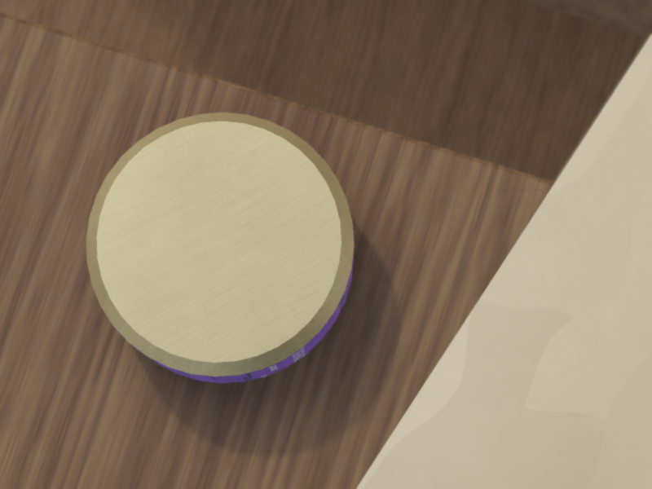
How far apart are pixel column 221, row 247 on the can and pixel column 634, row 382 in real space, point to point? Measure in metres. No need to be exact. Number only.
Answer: 0.14
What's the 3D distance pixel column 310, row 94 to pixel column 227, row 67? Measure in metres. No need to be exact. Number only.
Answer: 0.08
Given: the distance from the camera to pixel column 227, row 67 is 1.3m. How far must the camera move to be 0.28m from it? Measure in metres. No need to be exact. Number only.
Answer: 1.02
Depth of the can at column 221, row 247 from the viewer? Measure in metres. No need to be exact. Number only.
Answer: 0.45
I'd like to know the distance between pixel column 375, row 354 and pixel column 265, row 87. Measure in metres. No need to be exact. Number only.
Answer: 0.84
